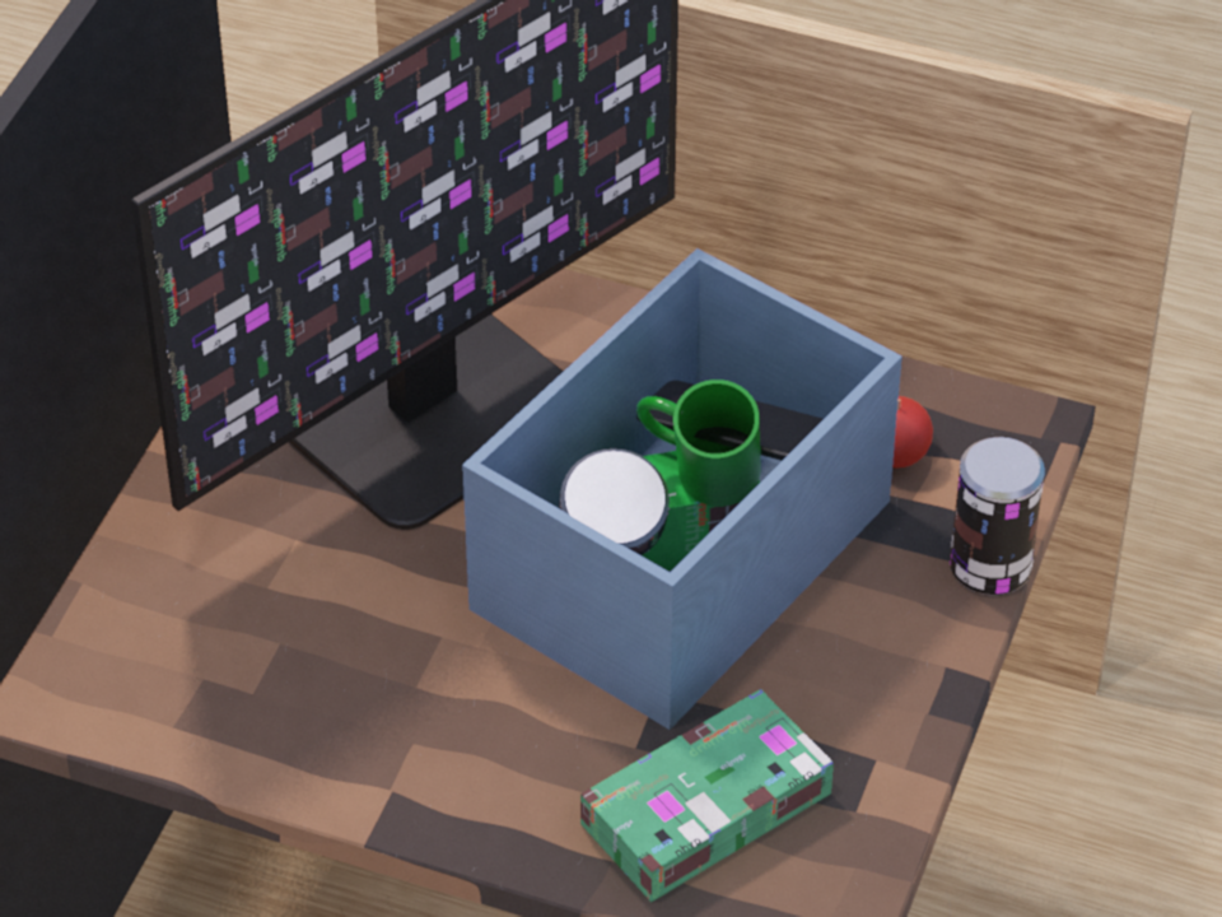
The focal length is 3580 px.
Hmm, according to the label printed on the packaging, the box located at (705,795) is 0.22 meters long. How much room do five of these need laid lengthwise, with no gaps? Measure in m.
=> 1.1 meters
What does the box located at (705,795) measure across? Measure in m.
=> roughly 0.12 meters
